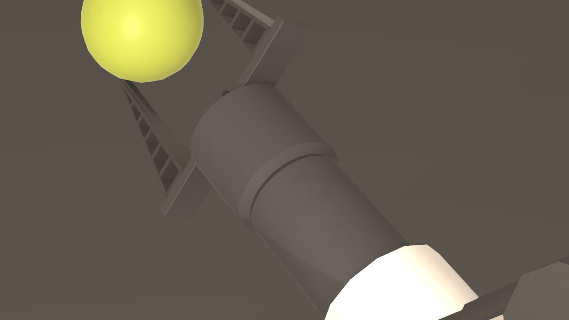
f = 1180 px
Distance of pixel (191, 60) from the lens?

Around 98.6 in.

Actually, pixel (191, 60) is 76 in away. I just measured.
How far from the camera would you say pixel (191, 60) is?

76 in.

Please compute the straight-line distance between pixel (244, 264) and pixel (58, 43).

Around 24.7 in.

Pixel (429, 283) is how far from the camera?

Around 15.7 in.

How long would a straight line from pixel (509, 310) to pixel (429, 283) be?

Around 5.2 in.

